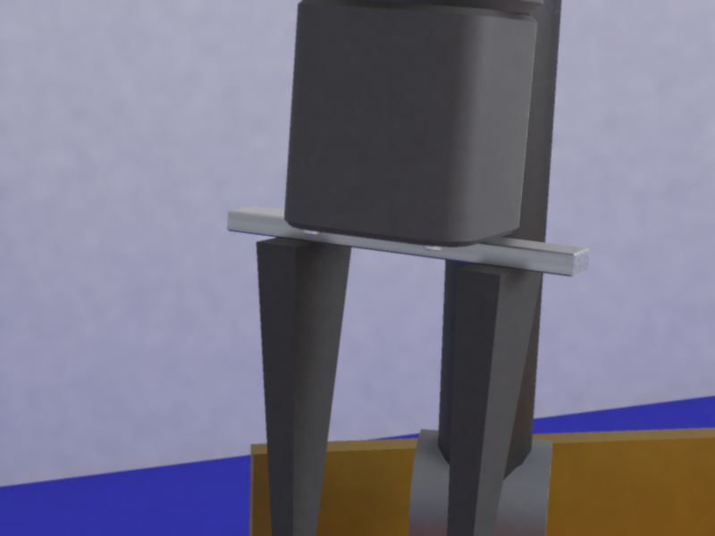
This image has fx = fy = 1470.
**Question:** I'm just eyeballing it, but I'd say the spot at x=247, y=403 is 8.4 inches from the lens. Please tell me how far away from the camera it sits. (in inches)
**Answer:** 136.7 inches

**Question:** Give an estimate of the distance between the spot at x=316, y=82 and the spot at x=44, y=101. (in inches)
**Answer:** 111 inches

